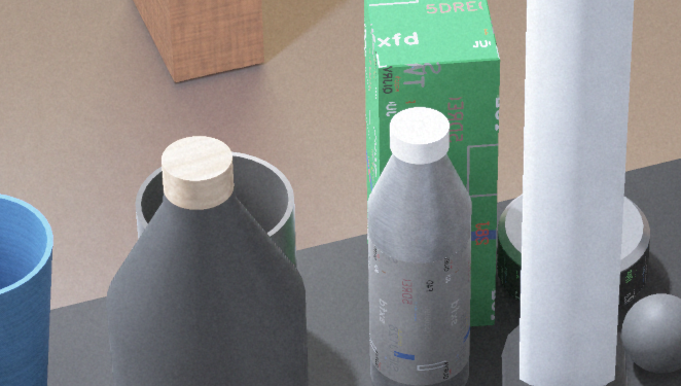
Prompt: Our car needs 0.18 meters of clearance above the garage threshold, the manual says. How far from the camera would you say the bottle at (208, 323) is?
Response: 1.23 meters

